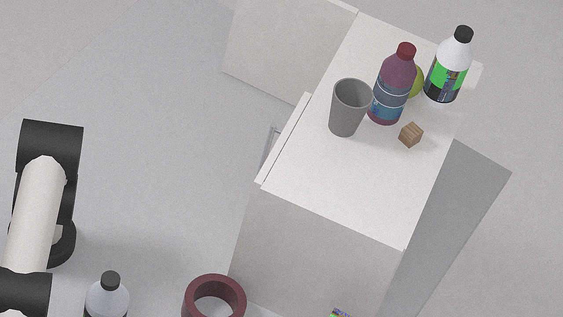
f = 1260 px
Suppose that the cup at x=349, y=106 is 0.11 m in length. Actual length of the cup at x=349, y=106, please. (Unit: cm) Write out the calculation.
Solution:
Real size ≈ 11.0 cm, as given
Answer: 11.0 cm
